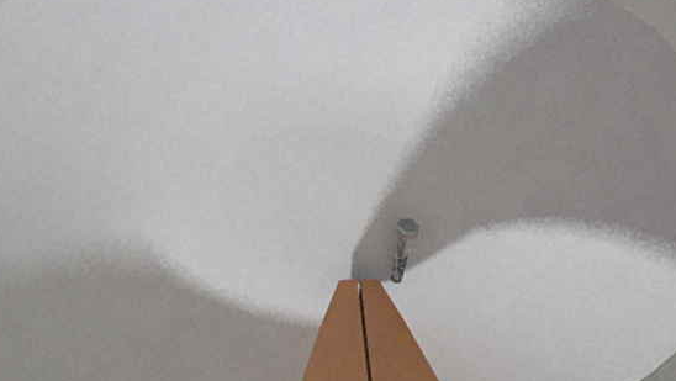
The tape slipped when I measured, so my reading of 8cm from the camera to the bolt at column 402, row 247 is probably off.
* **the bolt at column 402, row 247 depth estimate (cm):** 10
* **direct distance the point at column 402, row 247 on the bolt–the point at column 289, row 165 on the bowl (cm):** 3
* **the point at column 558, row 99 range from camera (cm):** 7
